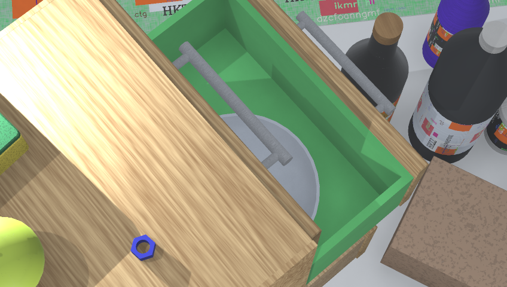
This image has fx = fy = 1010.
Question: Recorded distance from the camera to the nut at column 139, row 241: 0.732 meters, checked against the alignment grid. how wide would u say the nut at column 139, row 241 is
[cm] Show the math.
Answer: Depth = 73.2 cm, as given
Endpoints: (131, 251), (155, 243)
Apparent size = √((155 - 131)² + (251 - 243)²) = 25 px
Physical size = depth · apparent size / focal length = 73.2 · 25 / 1010 = 1.8 cm
